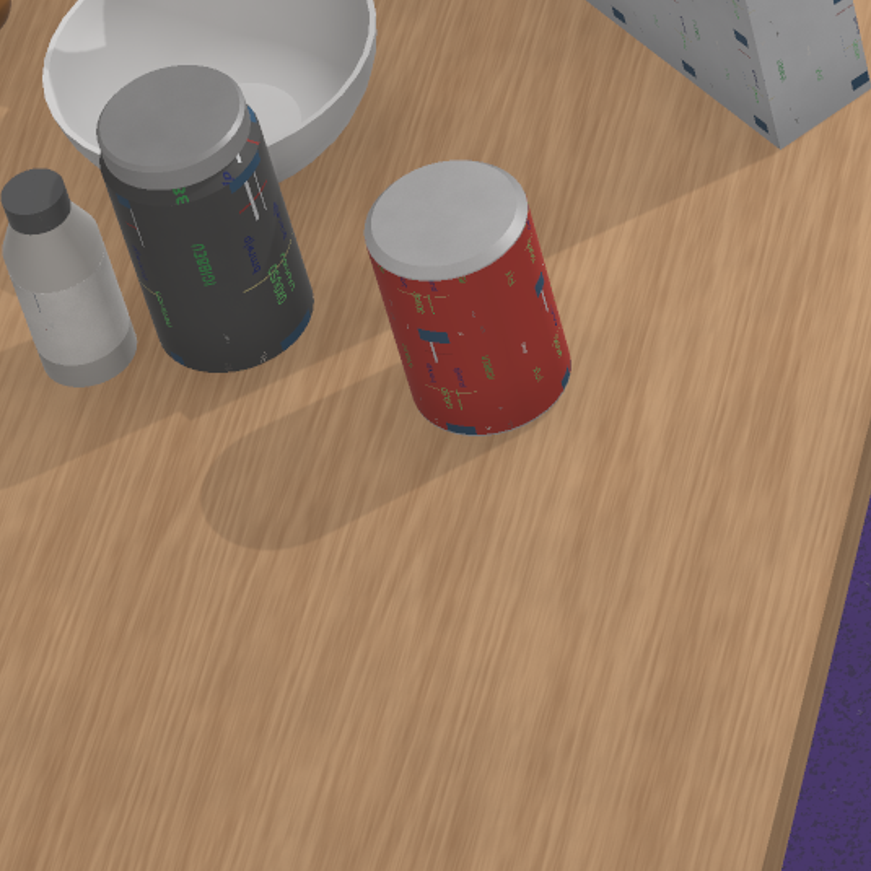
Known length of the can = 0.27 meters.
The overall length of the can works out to 0.27 meters.
